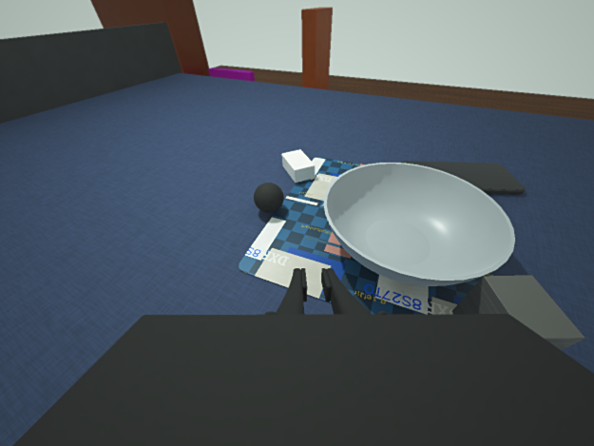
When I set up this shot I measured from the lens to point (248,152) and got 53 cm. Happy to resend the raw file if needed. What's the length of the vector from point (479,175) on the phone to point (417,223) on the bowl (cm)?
~18.9 cm

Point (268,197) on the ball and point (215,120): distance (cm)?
~46.4 cm

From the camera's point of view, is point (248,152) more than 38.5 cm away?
Yes

